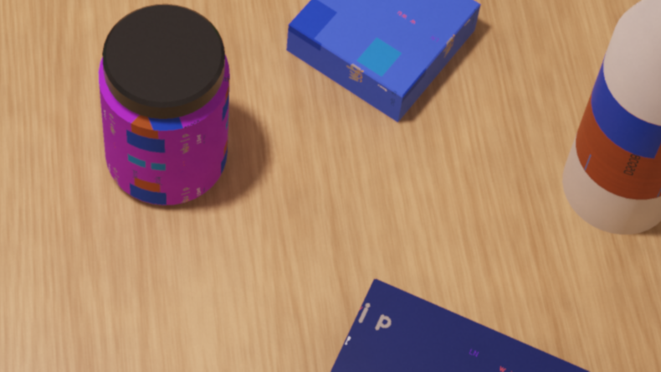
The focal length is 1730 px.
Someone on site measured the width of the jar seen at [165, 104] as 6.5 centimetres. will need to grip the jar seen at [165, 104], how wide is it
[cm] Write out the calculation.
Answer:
Real size ~ 6.5 cm (as stated)
There's nothing to calculate: the width is 6.5 cm.
